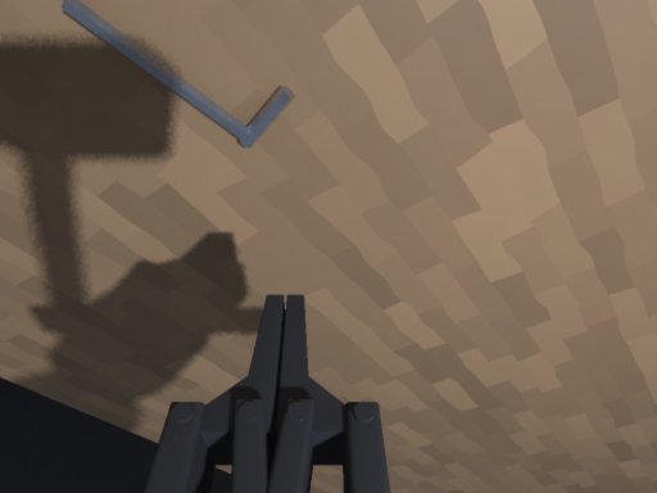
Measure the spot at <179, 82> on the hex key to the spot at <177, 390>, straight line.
The distance is about 262 millimetres.
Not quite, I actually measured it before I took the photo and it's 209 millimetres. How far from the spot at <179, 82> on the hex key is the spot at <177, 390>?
According to the information above, 209 millimetres.
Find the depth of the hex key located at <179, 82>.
It's 130 millimetres away.
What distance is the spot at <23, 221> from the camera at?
It's 176 millimetres away.
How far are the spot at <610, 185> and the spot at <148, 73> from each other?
It comes to 169 millimetres.
